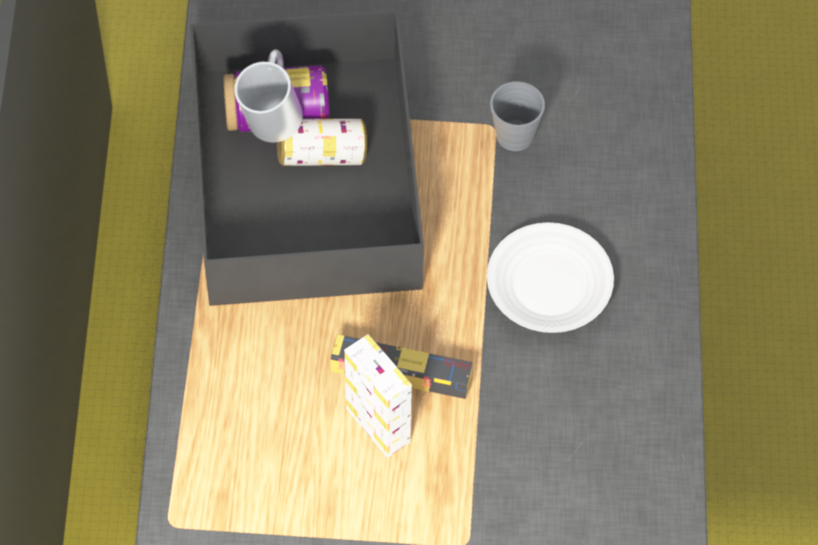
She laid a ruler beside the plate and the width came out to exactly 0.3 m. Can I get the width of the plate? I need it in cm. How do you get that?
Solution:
Physical size ≈ 30.0 cm (given)
No estimate is needed, so the answer is 30.0 cm.
